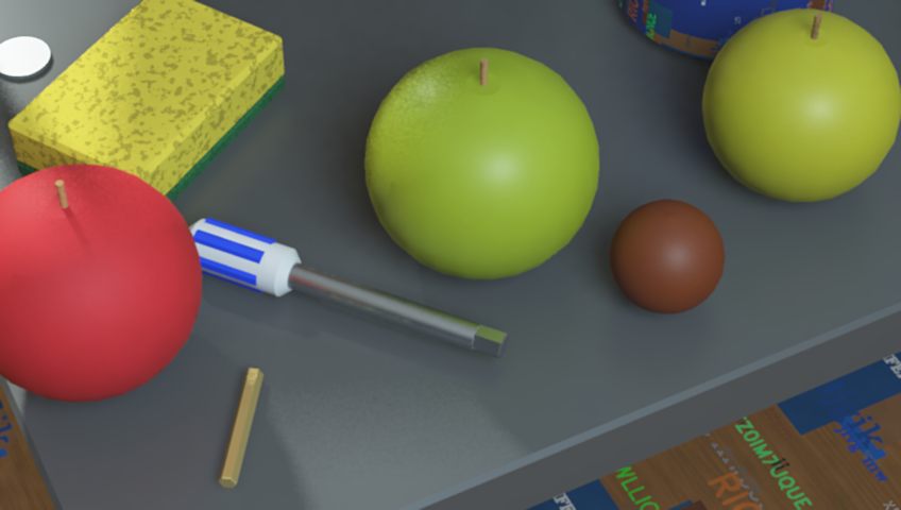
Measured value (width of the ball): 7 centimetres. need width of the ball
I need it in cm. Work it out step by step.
Actual size = 7.0 cm (given)
There's nothing to calculate: the width is 7.0 cm.
